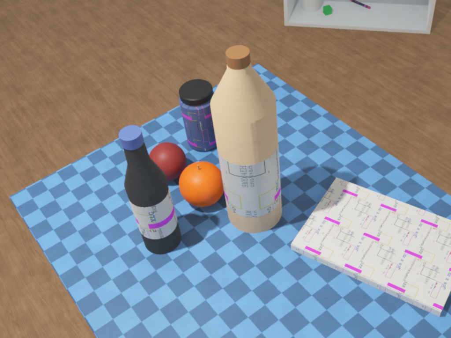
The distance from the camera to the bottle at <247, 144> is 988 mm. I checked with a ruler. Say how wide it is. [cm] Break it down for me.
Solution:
Depth ≈ 98.8 cm (from the question)
Opposite edges: (216, 144), (277, 134)
Apparent span = √((277 - 216)² + (144 - 134)²) = 62 px
Focal length ≈ 560 px
Physical span = depth × apparent span / focal length = 98.8 × 62 / 560 = 10.9 cm
